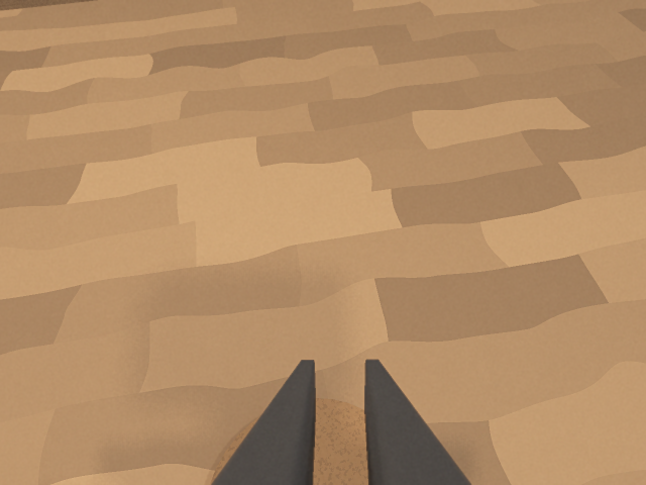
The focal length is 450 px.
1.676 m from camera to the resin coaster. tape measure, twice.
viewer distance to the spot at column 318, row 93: 0.39 m
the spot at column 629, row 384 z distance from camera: 0.219 m
